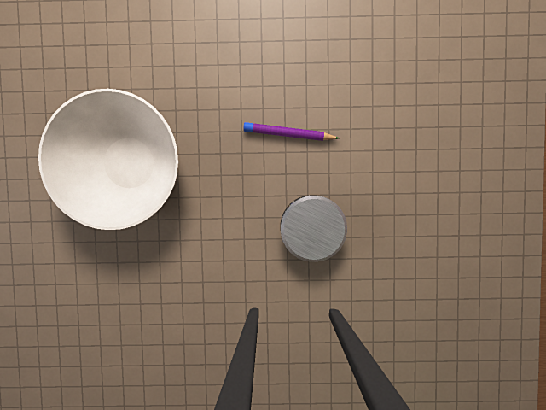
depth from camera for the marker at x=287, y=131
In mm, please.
443
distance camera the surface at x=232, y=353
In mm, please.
473
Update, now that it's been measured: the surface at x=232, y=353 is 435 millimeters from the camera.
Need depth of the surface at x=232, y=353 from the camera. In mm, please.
435
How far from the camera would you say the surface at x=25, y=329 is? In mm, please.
435
